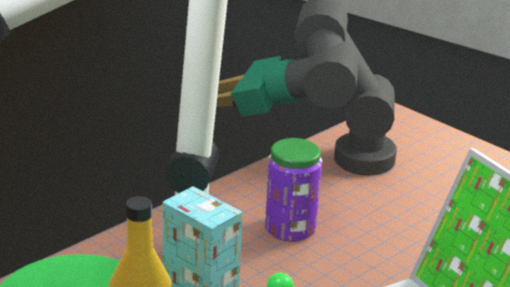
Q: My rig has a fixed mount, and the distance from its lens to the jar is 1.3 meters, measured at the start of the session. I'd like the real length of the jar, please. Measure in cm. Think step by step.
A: Depth = 130.0 cm (from the question)
Opposite edges: (289, 241), (296, 138)
Apparent size = sqrt((296 - 289)^2 + (241 - 138)^2) = 103 px
Focal length: about 1080 px
Real size = depth * apparent size / focal length = 130.0 * 103 / 1080 = 12.4 cm
